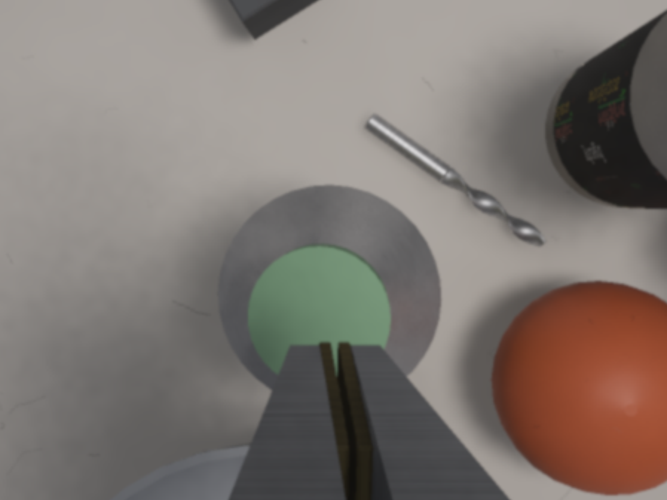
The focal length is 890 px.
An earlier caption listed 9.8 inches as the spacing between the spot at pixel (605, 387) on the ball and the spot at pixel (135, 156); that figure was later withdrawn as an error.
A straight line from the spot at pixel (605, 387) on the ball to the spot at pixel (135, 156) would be 7.1 inches long.
